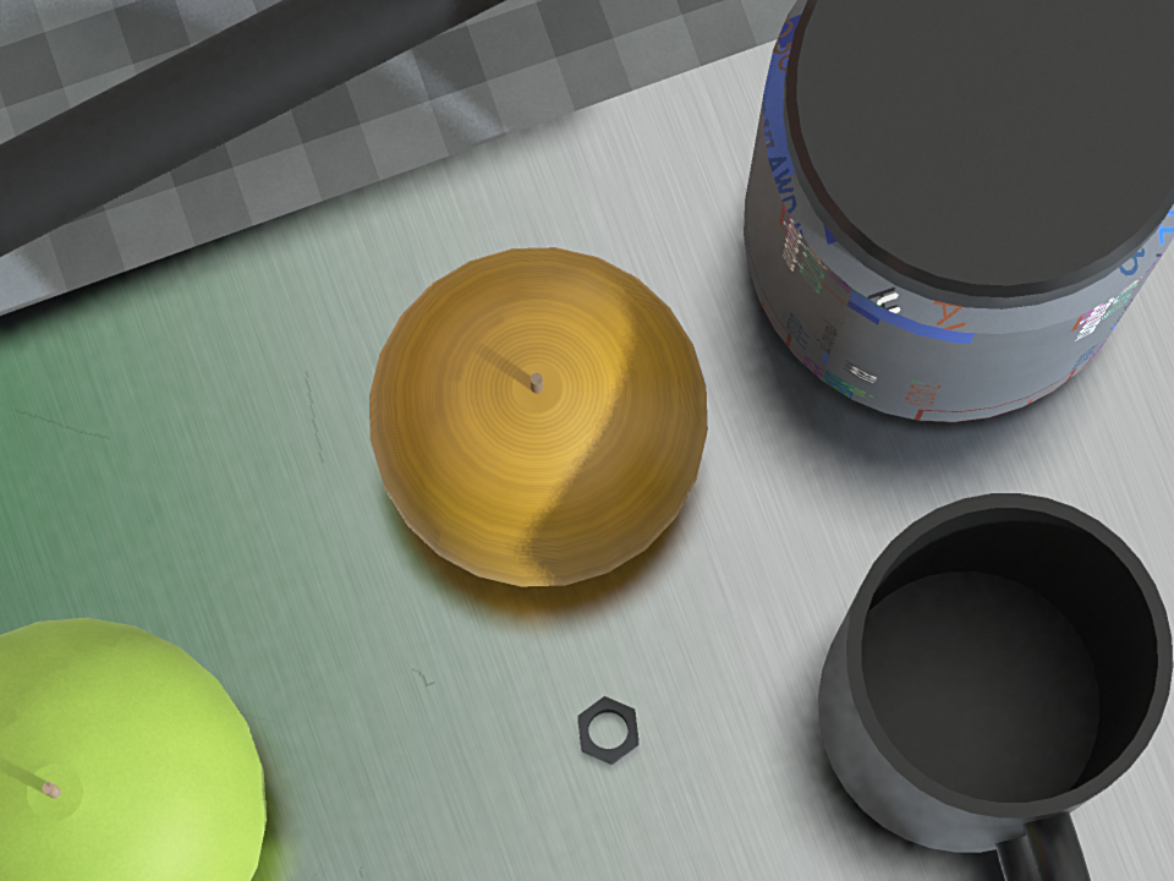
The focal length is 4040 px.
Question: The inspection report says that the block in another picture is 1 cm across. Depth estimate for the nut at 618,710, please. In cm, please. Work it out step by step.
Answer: True size ≈ 1.2 cm
Edge pixels: (580, 733), (636, 727)
Size in pixels = sqrt((636 - 580)^2 + (733 - 727)^2) = 56 px
Depth = focal length * true size / size in pixels = 4040 * 1.2 / 56 = 86.6 cm
